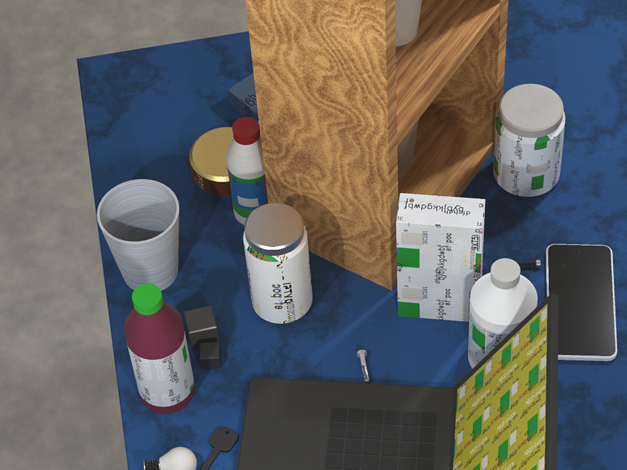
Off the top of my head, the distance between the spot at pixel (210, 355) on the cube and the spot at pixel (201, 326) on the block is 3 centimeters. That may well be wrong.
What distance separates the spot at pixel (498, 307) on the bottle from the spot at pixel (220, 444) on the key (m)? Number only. 0.33
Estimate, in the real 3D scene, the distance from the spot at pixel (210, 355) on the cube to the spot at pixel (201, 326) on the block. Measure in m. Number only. 0.04
